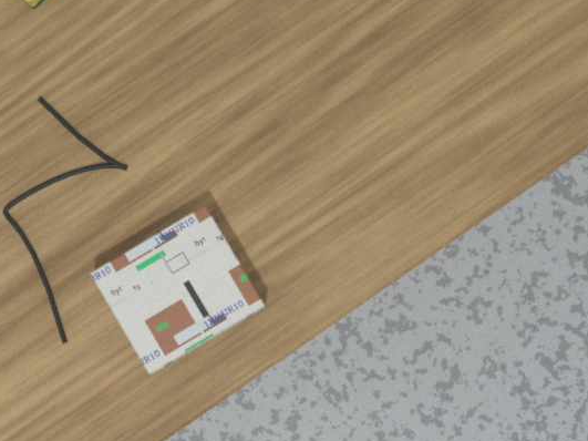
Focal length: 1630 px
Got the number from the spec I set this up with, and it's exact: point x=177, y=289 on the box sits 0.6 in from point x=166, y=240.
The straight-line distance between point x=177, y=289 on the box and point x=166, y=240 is 0.6 in.
